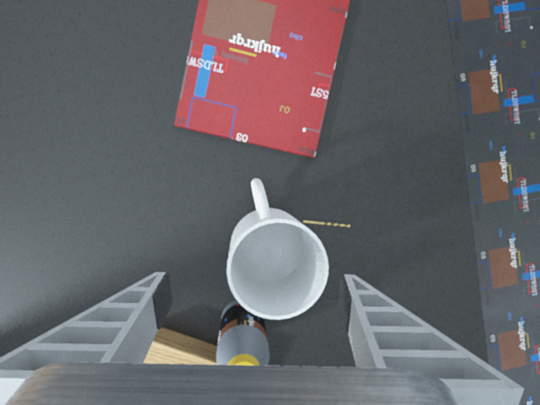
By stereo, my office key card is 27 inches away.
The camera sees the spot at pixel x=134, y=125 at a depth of 15 inches.
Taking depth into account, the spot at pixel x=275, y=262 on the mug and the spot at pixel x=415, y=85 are 11 inches apart.
